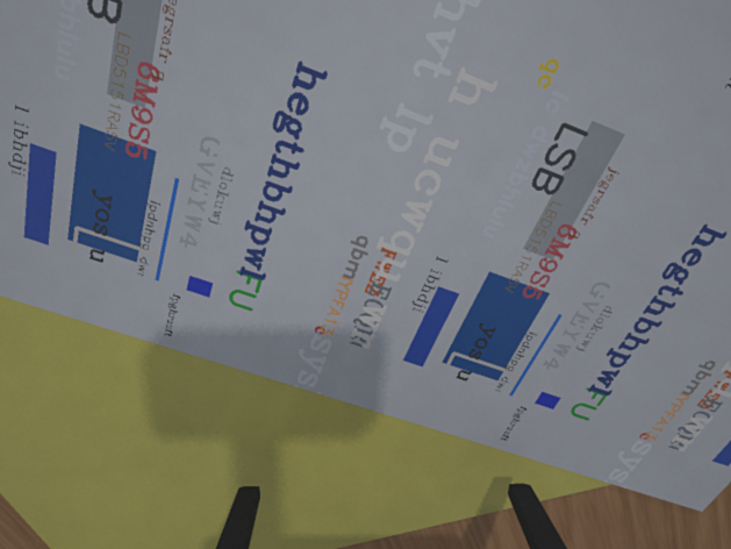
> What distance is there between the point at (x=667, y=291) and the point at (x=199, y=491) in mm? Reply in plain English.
About 159 mm.
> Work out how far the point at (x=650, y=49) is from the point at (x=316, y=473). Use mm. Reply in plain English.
Approximately 148 mm.
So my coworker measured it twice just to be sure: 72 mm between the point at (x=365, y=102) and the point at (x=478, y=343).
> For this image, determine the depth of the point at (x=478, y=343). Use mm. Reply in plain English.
That's 122 mm.
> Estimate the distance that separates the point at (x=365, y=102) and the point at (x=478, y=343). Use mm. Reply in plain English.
No need to estimate: it's 72 mm.
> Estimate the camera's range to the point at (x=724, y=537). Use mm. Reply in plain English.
154 mm from the camera.
